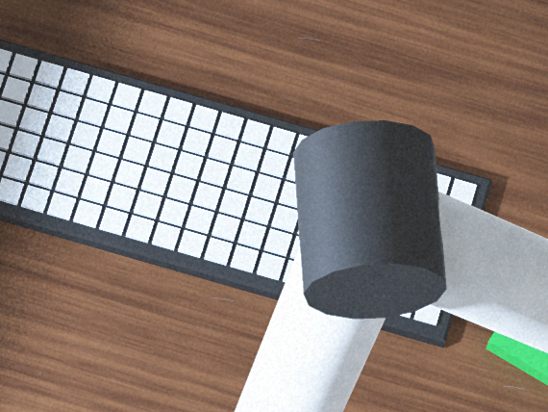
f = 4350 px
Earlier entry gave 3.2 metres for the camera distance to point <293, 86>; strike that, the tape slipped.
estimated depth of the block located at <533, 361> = 3.02 metres
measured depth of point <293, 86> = 3.11 metres
